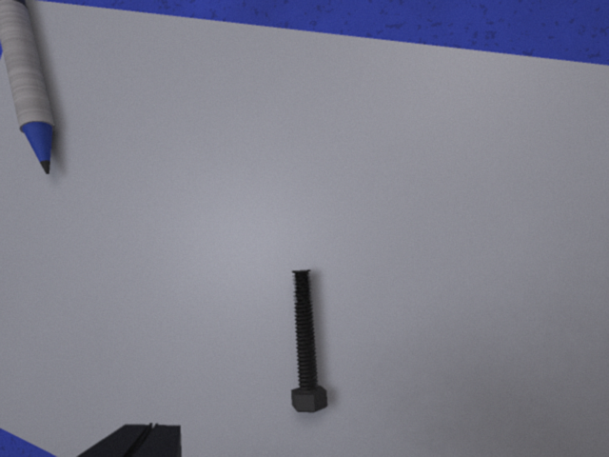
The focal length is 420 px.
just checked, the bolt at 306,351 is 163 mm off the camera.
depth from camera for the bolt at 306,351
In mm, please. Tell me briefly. I'll go with the given 163 mm.
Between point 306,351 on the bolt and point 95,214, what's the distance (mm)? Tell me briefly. I get 125 mm.
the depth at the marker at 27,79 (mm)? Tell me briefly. That's 208 mm.
